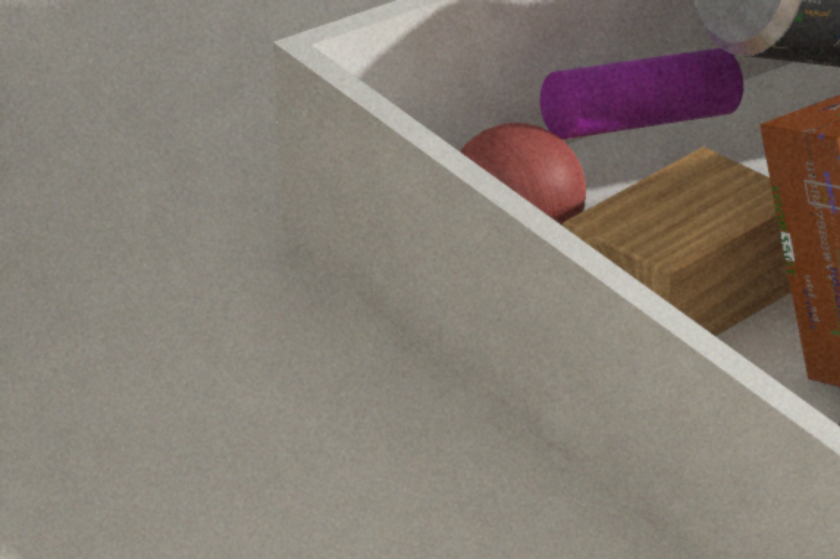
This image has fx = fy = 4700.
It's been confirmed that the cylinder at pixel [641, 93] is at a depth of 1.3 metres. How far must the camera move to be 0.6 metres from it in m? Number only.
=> 0.7
